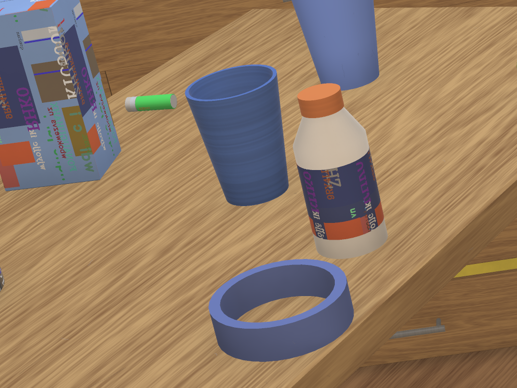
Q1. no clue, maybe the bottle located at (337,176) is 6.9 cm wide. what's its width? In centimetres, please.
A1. roughly 5.1 cm

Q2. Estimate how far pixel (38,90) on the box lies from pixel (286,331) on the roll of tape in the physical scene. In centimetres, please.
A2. About 43.1 cm apart.

